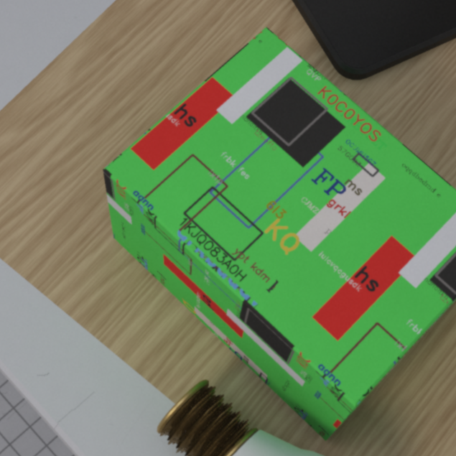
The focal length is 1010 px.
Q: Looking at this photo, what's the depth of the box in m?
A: 0.331 m
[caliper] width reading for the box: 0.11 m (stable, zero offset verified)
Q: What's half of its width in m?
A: 0.055 m
